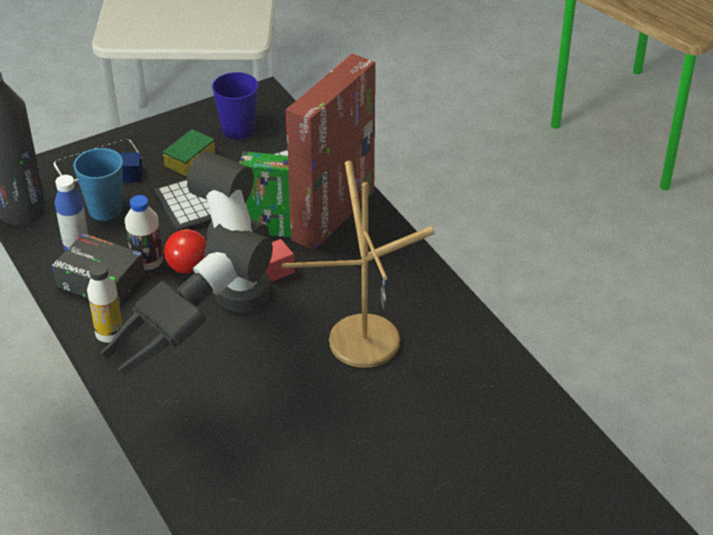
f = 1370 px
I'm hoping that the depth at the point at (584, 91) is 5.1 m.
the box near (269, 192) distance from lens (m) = 2.43
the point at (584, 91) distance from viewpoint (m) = 3.99
